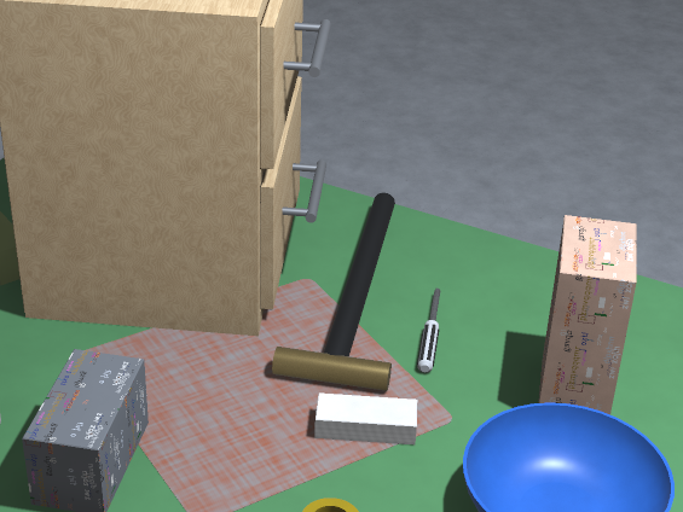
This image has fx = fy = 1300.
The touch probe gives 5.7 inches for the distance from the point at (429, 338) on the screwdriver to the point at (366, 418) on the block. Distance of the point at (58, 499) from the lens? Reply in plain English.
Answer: Measured from the camera, the point at (58, 499) is 42.7 inches away.
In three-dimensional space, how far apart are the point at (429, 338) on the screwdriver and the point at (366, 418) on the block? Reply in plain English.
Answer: The distance from the point at (429, 338) on the screwdriver to the point at (366, 418) on the block is 5.7 inches.
